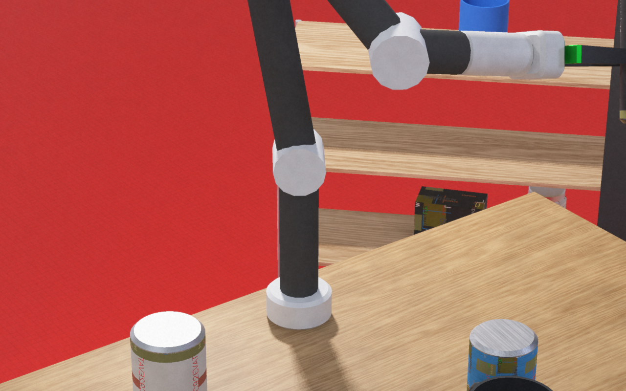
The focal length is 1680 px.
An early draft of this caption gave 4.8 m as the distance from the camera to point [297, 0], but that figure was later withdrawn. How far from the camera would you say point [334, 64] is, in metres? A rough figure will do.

2.9 m

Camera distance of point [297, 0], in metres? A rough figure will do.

5.3 m

